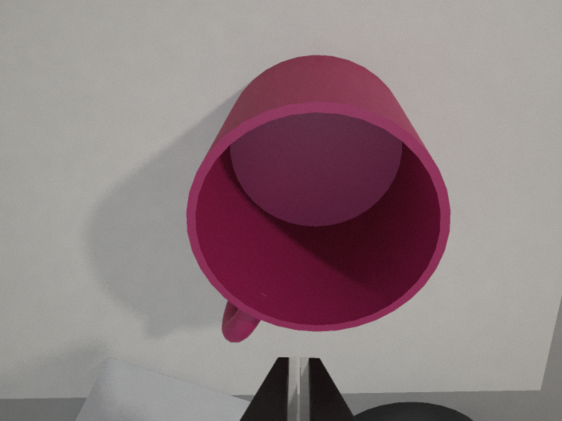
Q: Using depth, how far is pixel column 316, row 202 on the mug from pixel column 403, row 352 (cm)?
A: 11.1 cm
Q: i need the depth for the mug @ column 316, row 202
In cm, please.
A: 22.6 cm
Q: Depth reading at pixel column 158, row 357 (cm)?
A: 28.5 cm
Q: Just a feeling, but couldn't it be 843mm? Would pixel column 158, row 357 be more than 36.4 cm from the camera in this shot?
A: no
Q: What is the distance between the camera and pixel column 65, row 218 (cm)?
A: 24.3 cm
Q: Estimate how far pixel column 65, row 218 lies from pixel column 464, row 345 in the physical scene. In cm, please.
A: 22.7 cm
